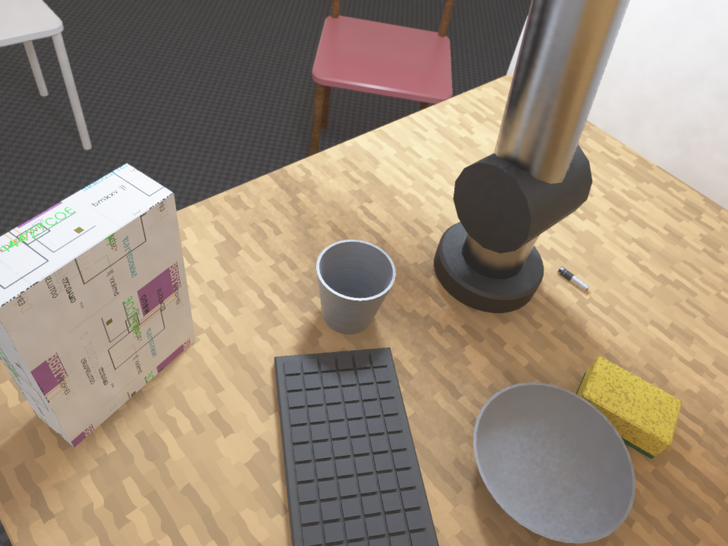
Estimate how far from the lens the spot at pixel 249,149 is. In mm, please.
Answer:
2189 mm
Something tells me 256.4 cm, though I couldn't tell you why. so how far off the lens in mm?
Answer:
2189 mm
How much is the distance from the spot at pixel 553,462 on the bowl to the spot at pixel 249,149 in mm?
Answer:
1838 mm
